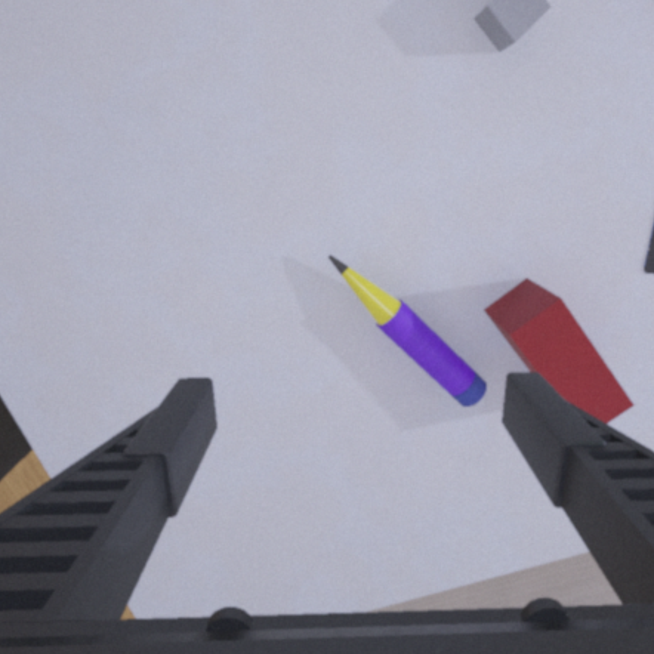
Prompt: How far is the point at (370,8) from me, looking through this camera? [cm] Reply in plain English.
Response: The distance from the camera to the point at (370,8) is 18.7 cm.

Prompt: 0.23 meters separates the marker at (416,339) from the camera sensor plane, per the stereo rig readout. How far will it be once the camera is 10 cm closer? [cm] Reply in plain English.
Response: Going by the figure you gave, it's 13 cm.

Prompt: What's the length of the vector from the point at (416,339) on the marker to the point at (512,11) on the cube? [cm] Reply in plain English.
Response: As the crow flies, the point at (416,339) on the marker to the point at (512,11) on the cube is 15.1 cm.

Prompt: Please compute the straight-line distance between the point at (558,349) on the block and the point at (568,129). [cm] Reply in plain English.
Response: The point at (558,349) on the block and the point at (568,129) are 10.8 cm apart.

